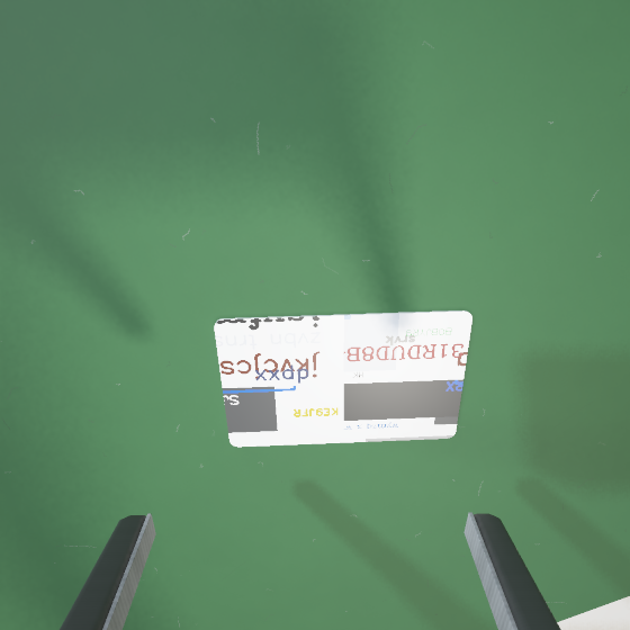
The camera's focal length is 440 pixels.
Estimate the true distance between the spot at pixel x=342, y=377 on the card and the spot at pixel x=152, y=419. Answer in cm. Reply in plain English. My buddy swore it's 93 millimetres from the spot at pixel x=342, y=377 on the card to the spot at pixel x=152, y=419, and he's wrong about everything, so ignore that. Straight-line distance, the spot at pixel x=342, y=377 on the card to the spot at pixel x=152, y=419: 7.1cm.
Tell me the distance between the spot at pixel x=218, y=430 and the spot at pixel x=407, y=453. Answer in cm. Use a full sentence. Between the spot at pixel x=218, y=430 and the spot at pixel x=407, y=453, the distance is 7.4cm.
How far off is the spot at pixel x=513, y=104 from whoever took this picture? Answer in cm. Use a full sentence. The range from the camera to the spot at pixel x=513, y=104 is 12cm.
